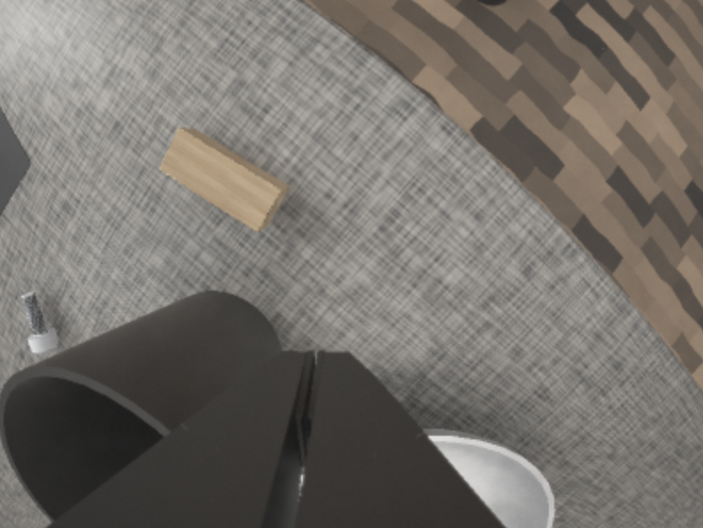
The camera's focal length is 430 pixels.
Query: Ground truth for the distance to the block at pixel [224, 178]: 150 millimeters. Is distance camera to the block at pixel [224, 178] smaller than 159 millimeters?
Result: Yes.
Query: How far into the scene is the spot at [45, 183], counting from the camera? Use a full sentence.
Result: Along the camera's viewing axis, the spot at [45, 183] is 173 millimeters out.
